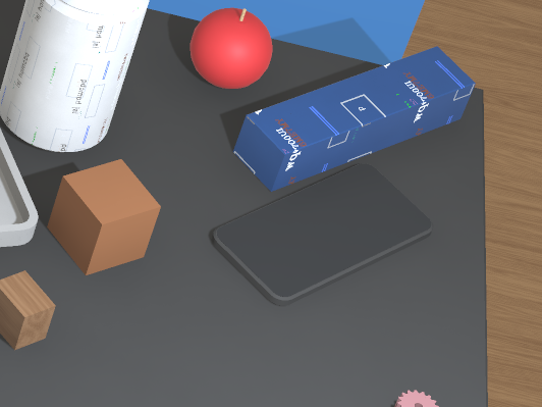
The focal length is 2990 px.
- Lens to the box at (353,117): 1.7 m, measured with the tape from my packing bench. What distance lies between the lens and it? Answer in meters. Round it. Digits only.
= 1.7
